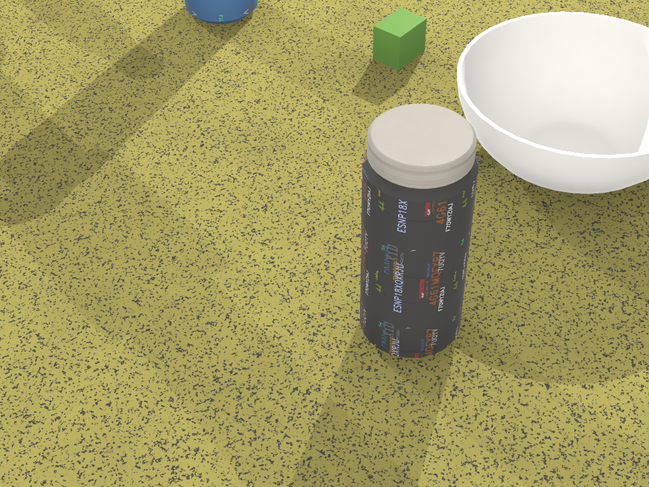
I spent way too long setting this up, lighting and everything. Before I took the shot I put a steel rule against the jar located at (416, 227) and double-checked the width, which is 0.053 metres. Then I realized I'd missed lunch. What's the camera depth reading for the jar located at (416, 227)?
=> Depth: 0.476 metres.
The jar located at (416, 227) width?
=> 0.053 metres wide.
